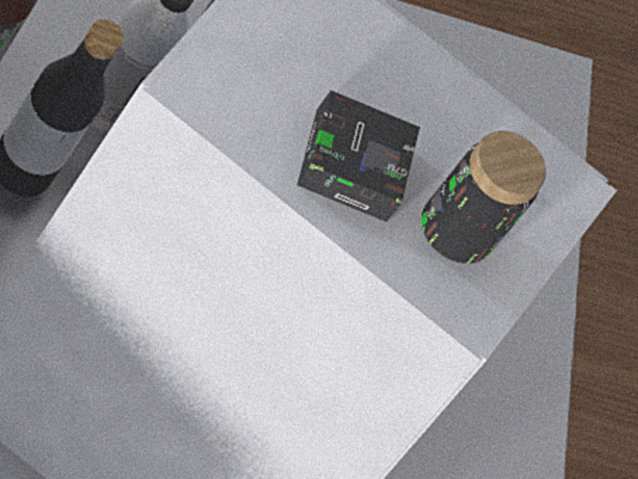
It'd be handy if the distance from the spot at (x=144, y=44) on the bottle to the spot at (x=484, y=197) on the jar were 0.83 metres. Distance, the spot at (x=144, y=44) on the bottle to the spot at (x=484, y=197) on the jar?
0.63 metres.
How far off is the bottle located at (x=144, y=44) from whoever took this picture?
4.02 metres.
